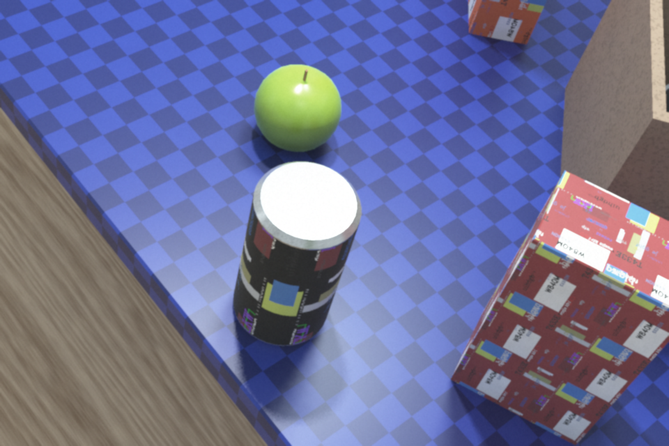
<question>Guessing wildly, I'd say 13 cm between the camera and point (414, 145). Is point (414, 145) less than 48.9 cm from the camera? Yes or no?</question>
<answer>no</answer>
